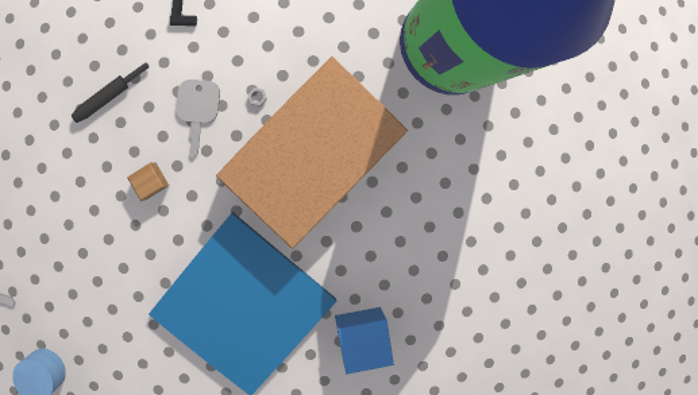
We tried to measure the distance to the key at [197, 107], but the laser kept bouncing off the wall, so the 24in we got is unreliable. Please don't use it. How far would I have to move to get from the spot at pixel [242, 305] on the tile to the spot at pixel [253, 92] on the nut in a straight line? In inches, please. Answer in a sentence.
The 3D distance between the spot at pixel [242, 305] on the tile and the spot at pixel [253, 92] on the nut comes to 5in.
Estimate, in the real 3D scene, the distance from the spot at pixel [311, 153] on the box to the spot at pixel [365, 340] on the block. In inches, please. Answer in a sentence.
A string stretched from the spot at pixel [311, 153] on the box to the spot at pixel [365, 340] on the block would measure 4.4in.
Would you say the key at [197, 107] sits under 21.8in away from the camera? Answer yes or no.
Yes
